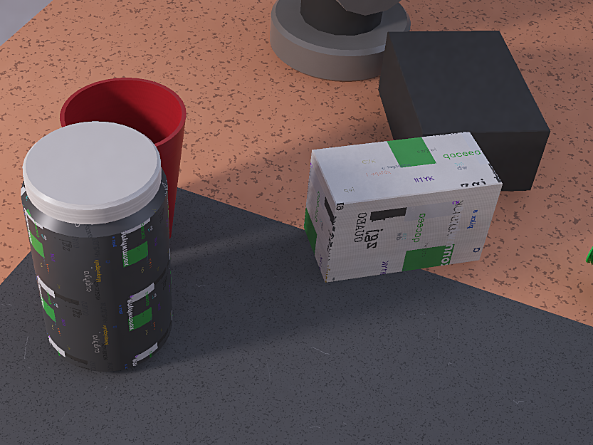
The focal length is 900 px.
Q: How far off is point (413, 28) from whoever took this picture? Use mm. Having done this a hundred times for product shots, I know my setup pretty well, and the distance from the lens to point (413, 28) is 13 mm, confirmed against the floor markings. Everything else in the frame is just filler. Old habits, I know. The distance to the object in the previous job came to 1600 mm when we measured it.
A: It looks closer to 940 mm, so I'd double-check that 13 mm.
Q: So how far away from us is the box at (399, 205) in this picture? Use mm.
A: I'd say 634 mm.
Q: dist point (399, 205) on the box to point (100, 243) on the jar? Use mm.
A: ~222 mm
